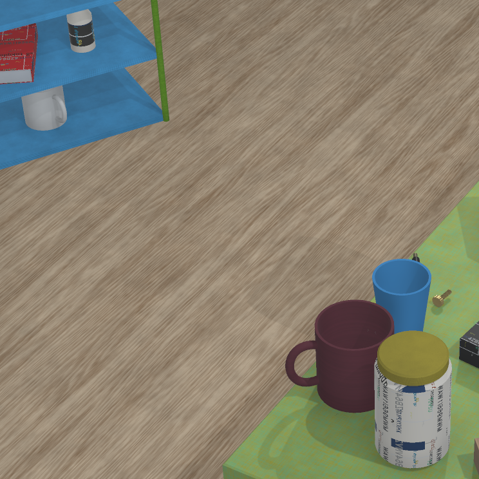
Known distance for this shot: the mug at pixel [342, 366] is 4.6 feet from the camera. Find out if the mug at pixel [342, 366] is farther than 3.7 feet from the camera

Yes

